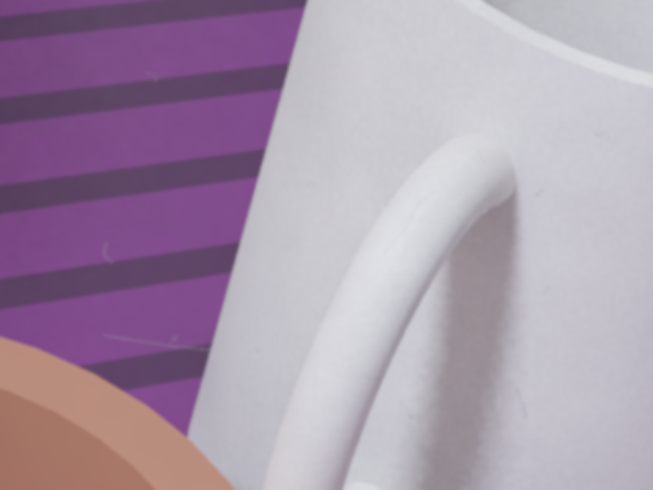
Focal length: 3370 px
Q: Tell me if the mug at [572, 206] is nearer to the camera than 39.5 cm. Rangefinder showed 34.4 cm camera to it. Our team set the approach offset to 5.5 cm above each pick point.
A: yes
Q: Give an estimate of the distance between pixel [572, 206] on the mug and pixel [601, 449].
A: 3.3 cm
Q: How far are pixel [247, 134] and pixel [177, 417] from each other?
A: Straight line: 6.2 cm.
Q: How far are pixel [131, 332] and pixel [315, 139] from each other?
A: I get 6.8 cm.
